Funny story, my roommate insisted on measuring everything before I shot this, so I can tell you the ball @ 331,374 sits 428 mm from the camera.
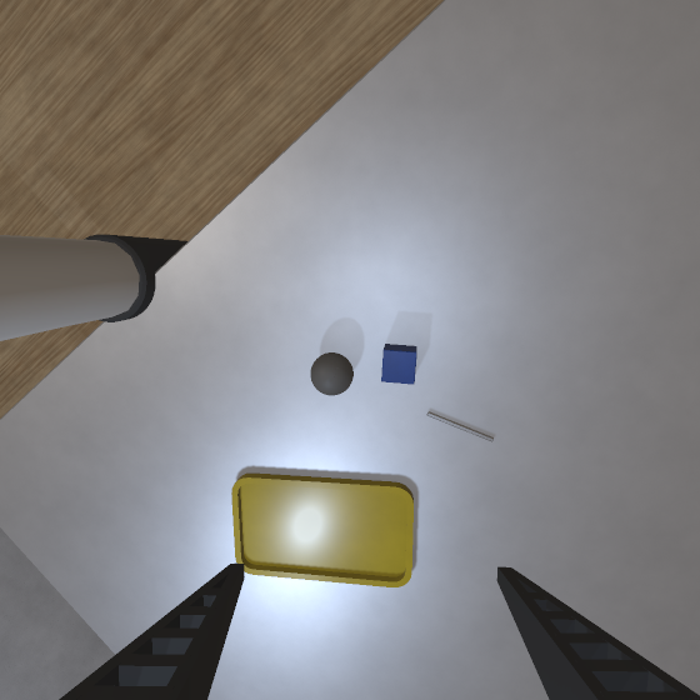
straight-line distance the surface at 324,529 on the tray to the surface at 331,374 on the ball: 194 mm.
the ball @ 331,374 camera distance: 428 mm.
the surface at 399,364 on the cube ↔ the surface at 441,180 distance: 176 mm.
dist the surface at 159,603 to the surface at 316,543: 225 mm.
